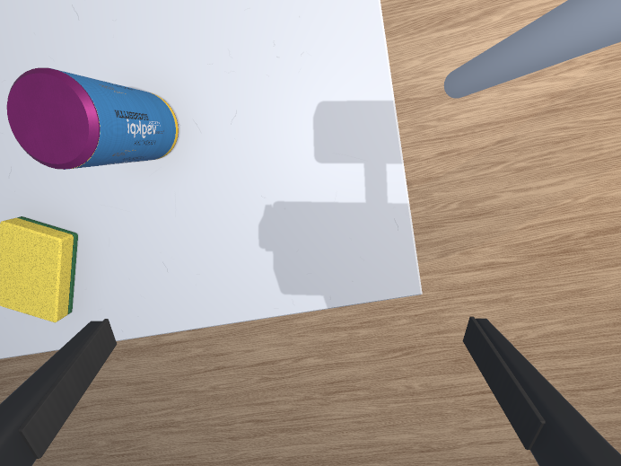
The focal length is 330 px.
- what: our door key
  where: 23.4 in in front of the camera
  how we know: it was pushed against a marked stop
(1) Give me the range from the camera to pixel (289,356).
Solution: 56.7 in.
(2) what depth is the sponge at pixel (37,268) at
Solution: 14.5 in.
